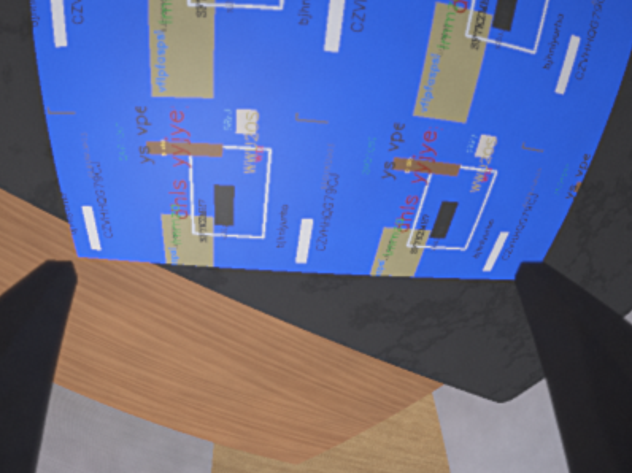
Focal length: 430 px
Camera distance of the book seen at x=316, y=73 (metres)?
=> Approx. 0.143 metres.
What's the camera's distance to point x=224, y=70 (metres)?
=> Approx. 0.139 metres.
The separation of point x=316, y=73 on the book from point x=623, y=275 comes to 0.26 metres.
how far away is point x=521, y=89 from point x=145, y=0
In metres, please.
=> Approx. 0.144 metres.
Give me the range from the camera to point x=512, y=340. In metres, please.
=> Approx. 0.284 metres.
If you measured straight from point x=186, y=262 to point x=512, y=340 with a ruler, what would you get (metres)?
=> Approx. 0.23 metres.
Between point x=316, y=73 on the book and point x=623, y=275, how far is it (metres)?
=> 0.26 metres.
